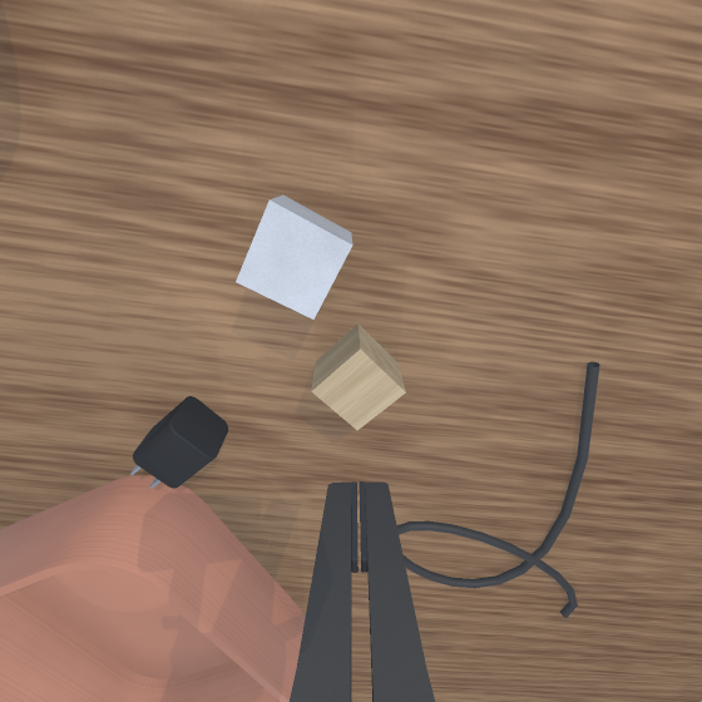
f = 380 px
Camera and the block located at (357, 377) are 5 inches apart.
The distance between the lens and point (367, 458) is 7 inches.
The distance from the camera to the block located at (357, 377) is 5 inches.
